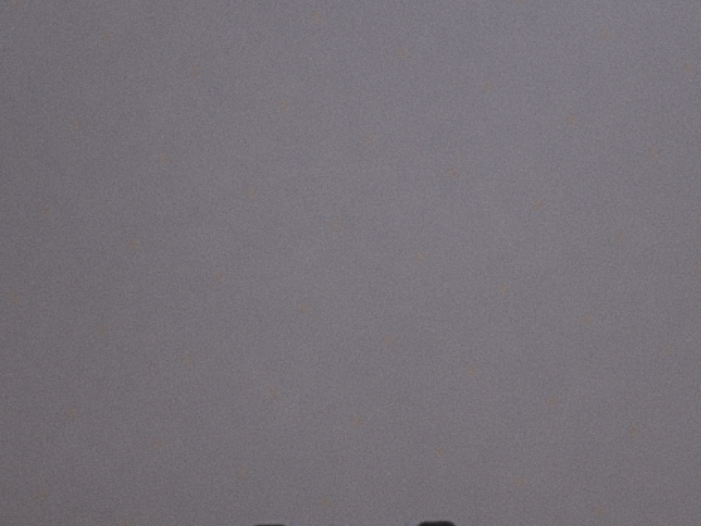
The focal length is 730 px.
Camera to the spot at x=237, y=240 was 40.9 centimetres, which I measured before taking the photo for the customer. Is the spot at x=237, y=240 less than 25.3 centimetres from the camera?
no
